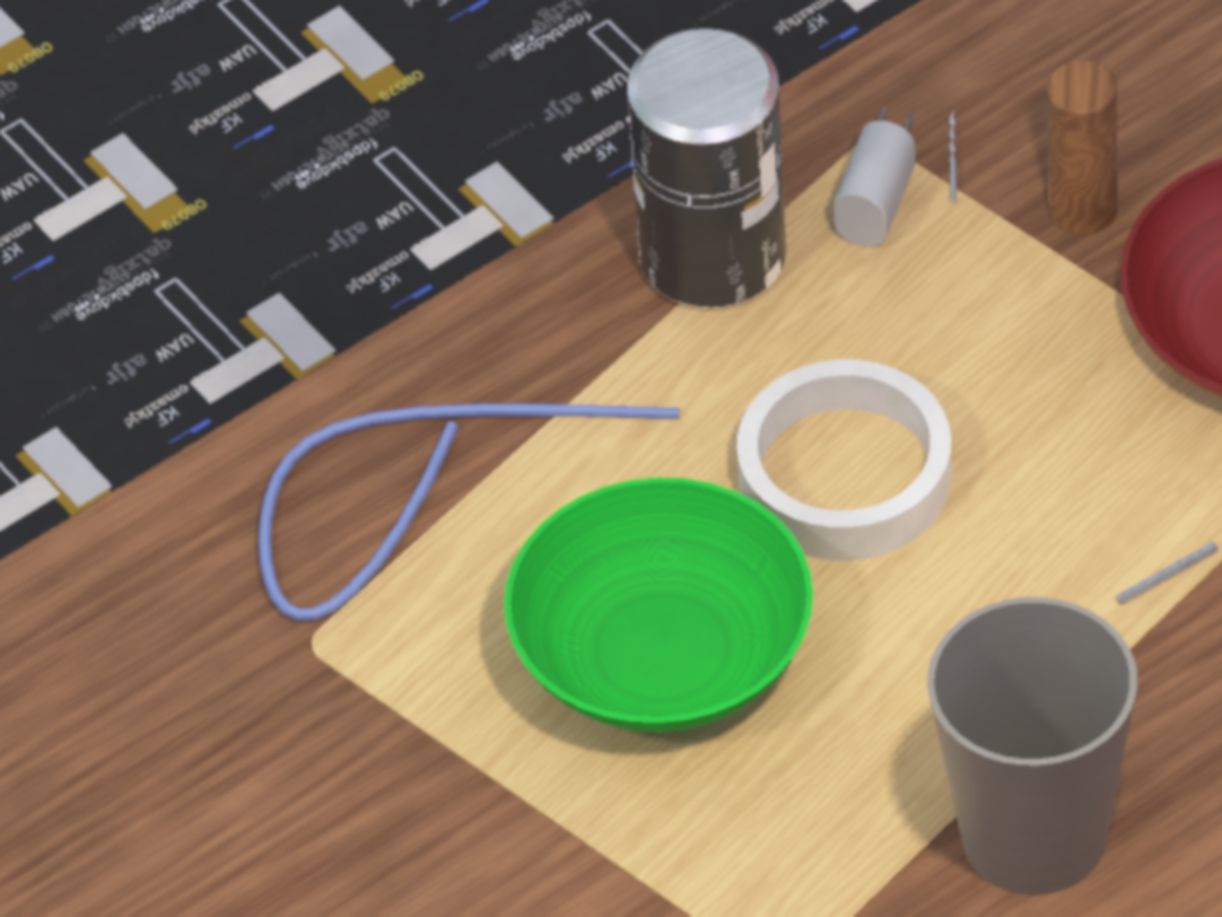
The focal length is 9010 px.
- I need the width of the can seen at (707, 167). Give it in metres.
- About 0.06 m.
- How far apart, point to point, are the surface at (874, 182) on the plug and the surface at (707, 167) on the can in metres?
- About 0.11 m.
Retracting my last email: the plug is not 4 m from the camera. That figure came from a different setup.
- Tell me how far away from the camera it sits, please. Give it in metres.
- About 4.02 m.
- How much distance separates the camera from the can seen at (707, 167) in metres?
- About 3.94 m.
